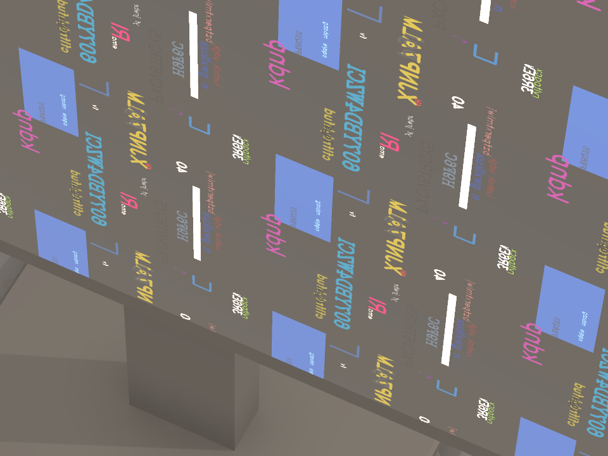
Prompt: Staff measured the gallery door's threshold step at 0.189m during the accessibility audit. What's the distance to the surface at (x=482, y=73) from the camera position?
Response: It's roughly 1.048m from the lens.

